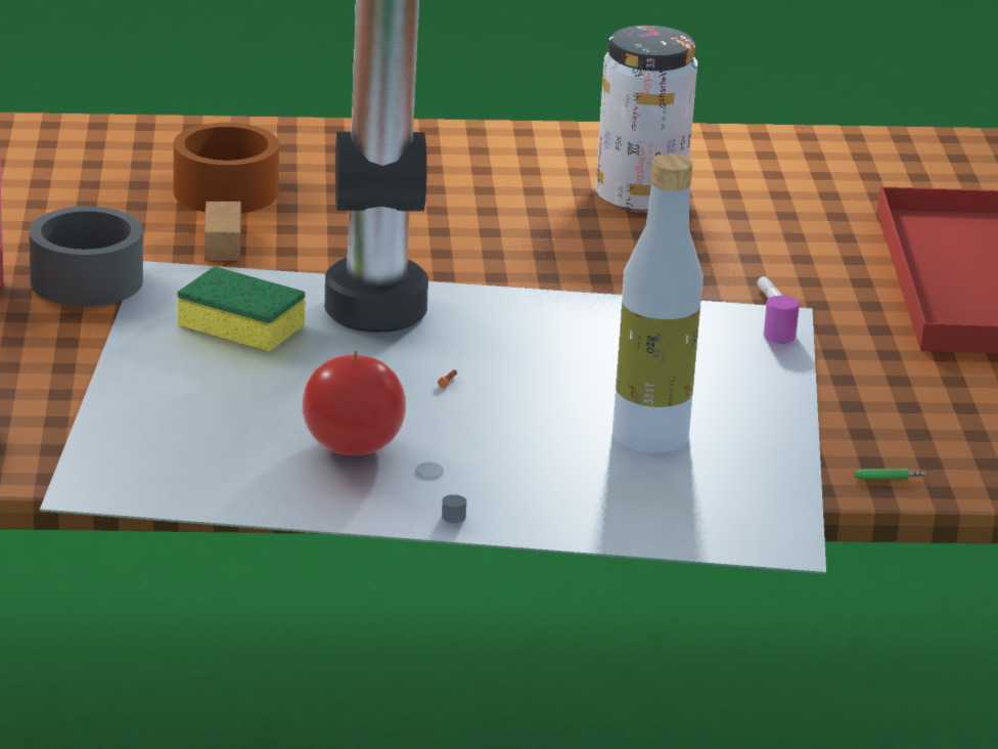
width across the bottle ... 0.2 ft
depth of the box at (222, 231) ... 8.7 ft
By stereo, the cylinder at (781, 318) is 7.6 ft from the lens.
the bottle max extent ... 0.7 ft
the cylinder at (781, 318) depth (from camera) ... 7.6 ft
